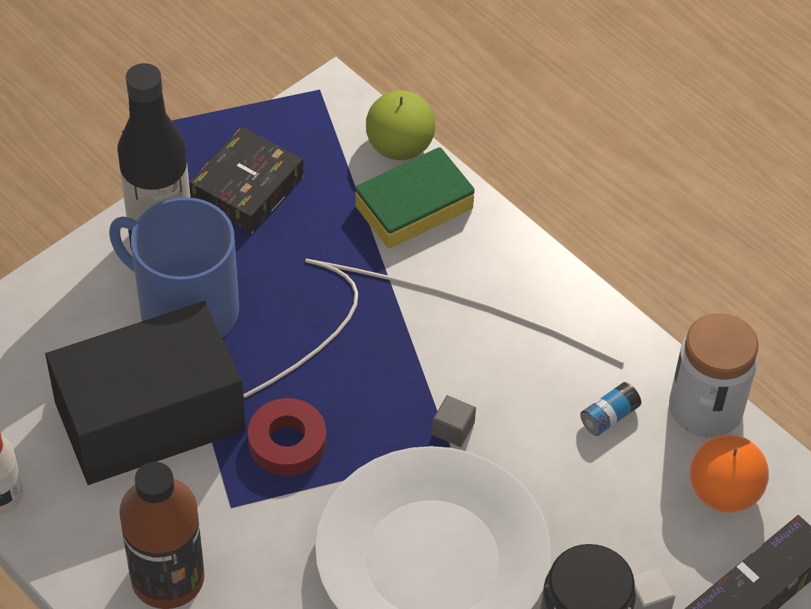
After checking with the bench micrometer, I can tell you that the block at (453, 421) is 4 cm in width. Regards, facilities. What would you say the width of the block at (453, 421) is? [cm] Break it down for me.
Real size = 4.0 cm (given)
So the width is 4.0 cm.
